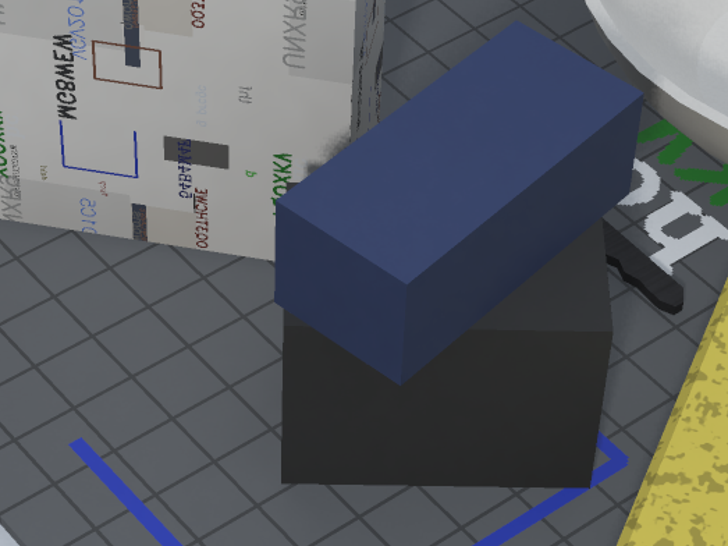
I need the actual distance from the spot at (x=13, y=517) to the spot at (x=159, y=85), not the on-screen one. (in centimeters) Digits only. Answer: 8.7
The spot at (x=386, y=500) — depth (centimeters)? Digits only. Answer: 47.9
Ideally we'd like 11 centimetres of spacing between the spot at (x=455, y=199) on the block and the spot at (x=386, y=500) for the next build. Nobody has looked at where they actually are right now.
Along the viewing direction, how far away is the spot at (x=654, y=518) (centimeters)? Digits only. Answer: 44.2
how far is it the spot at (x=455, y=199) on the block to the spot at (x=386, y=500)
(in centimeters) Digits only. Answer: 6.9
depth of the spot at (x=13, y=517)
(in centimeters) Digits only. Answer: 47.3
